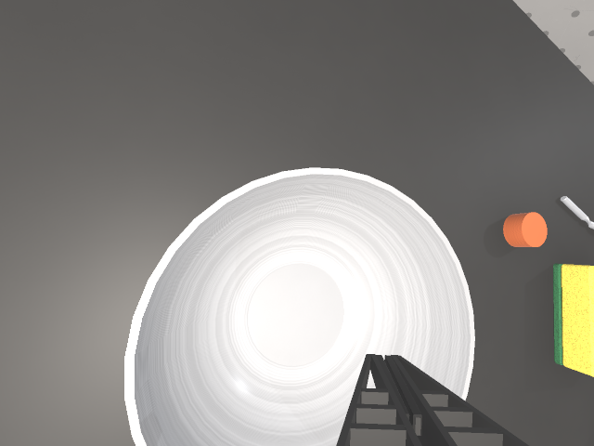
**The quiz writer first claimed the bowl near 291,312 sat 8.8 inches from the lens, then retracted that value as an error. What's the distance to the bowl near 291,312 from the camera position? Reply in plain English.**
Roughly 7.3 inches from the viewpoint.

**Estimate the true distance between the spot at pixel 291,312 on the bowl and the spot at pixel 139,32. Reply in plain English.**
I get 7.7 inches.

